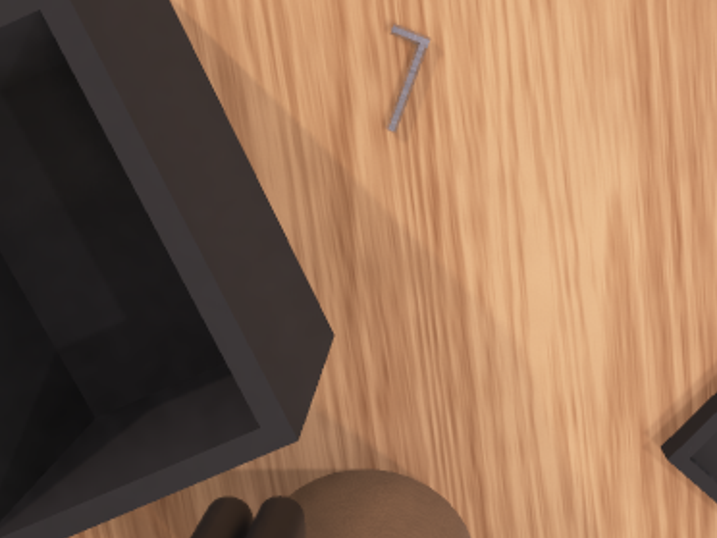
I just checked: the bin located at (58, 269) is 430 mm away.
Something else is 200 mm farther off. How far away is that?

630 mm

